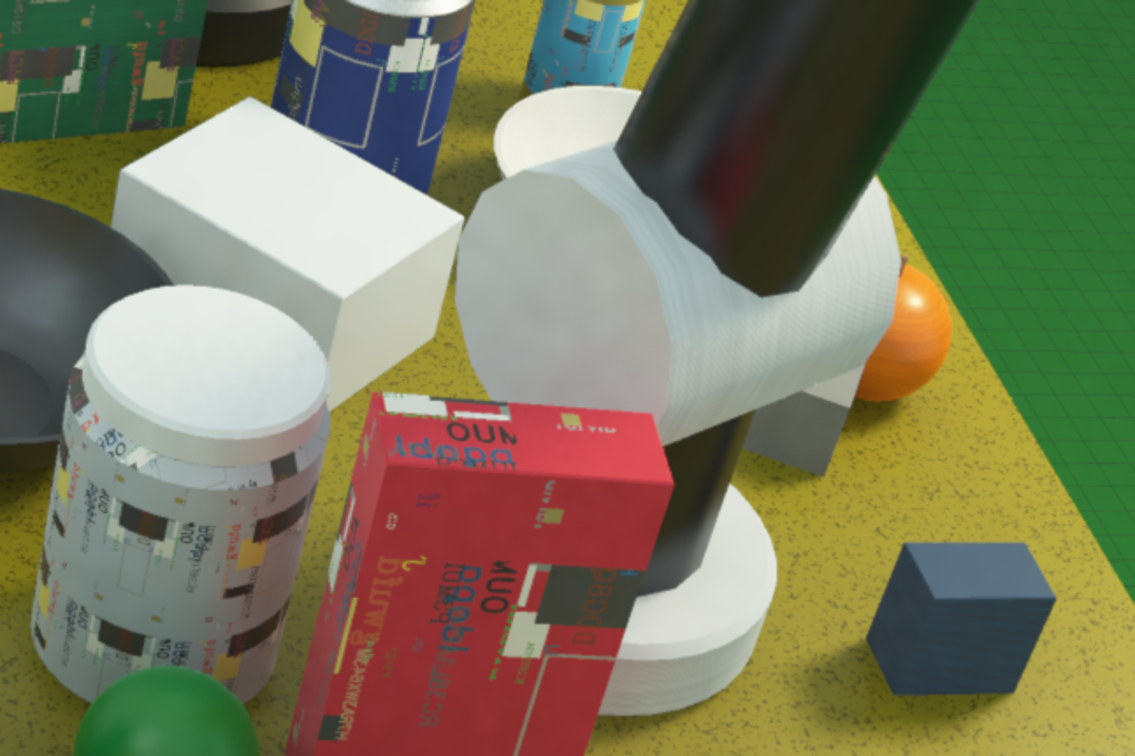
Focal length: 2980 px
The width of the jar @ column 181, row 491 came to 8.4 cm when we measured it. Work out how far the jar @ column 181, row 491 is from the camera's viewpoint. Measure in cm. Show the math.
Physical size ~ 8.4 cm, as given
Opposite edges: (55, 479), (308, 520)
Size in the image = sqrt((308 - 55)**2 + (520 - 479)**2) = 256 px
Distance = focal length * physical size / size in the image = 2980 * 8.4 / 256 = 97.8 cm
